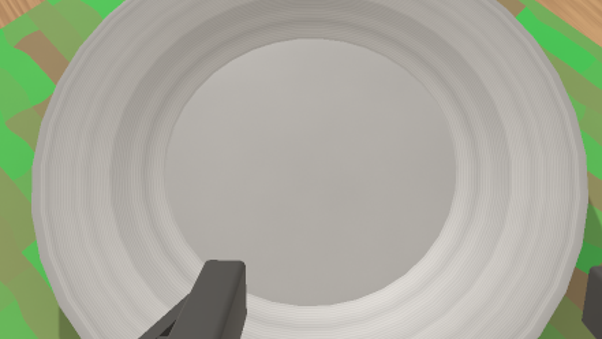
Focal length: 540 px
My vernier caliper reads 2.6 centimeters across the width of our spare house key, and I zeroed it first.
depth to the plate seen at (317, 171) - 23 centimeters
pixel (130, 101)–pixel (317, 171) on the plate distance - 9 centimeters
